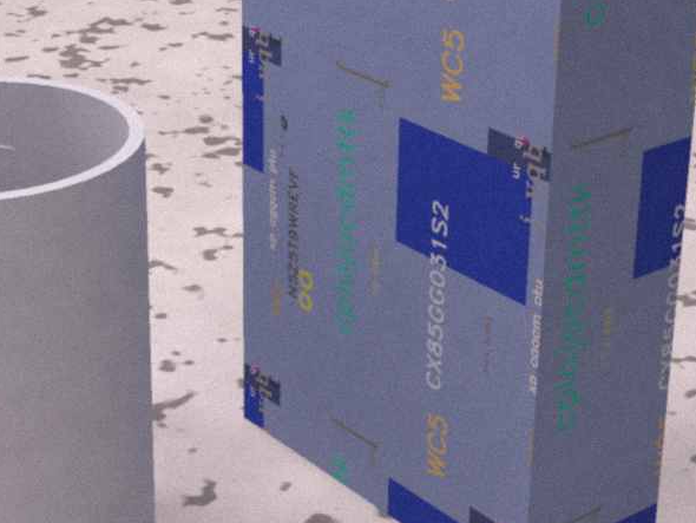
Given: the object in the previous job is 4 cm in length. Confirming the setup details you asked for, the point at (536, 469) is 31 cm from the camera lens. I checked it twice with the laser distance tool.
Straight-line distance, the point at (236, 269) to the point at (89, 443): 14 cm.
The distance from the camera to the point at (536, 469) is 31 cm.
